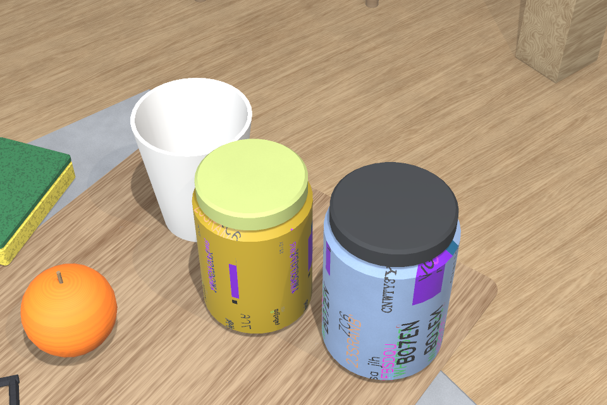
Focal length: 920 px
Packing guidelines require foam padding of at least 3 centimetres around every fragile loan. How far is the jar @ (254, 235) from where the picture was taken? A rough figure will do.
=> 57 centimetres
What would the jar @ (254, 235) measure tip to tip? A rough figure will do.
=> 13 centimetres
